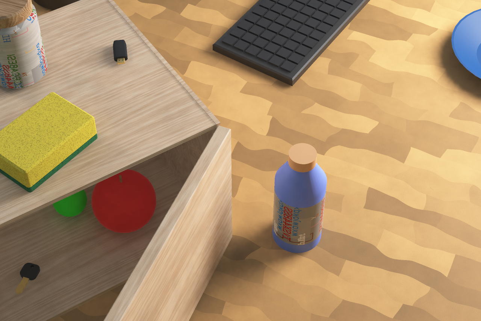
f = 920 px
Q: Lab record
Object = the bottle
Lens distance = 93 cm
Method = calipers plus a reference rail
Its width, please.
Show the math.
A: Depth = 93.0 cm (as stated)
Edge pixels: (274, 196), (324, 199)
Size in pixels = √((324 - 274)² + (199 - 196)²) = 50 px
True size = depth · size in pixels / focal length = 93.0 · 50 / 920 = 5.1 cm
